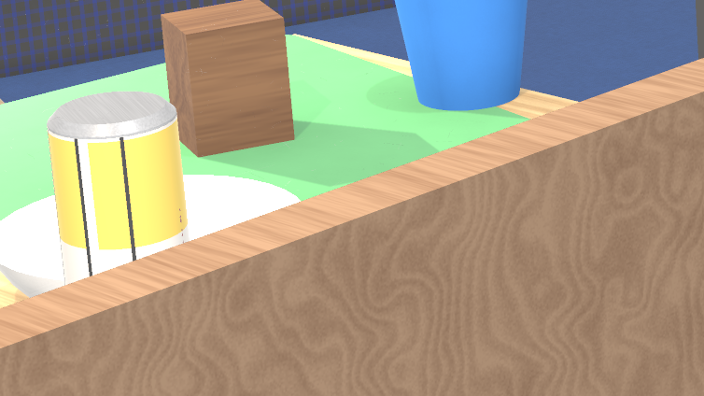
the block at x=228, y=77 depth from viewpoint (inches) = 69
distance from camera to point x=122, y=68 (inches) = 206
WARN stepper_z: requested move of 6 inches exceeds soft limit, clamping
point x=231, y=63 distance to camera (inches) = 69
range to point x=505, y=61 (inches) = 71
